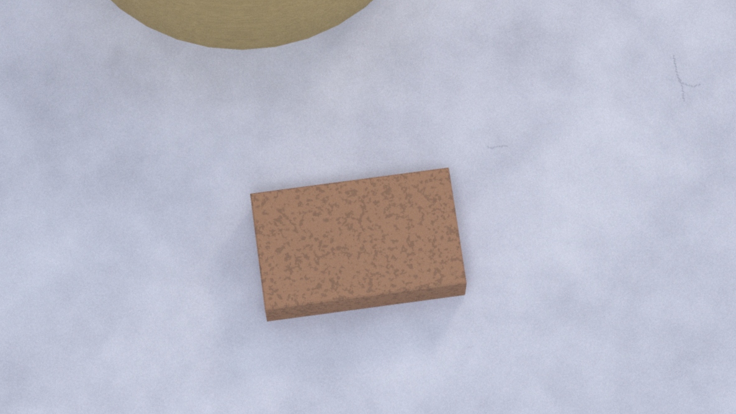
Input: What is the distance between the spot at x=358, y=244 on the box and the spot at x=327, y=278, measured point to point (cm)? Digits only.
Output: 2.3
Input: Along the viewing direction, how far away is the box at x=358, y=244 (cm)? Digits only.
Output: 116.2
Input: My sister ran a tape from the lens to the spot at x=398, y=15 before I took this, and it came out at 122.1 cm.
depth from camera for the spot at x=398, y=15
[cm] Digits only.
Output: 122.1
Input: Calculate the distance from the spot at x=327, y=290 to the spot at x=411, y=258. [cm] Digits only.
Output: 4.3
